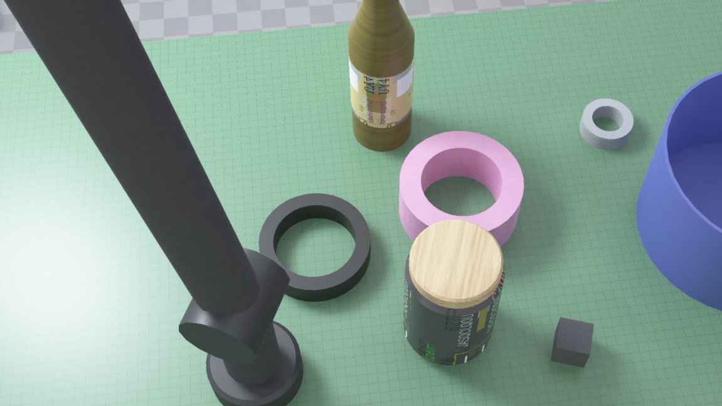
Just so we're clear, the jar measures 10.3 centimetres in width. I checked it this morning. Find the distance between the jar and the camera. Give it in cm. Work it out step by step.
Actual size ~ 10.3 cm (given)
Endpoints: (404, 290), (500, 294)
Size in the image = sqrt((500 - 404)**2 + (294 - 290)**2) = 96 px
Focal length ~ 930 px
Distance from the camera = focal length * actual size / size in the image = 930 * 10.3 / 96 = 99.8 cm
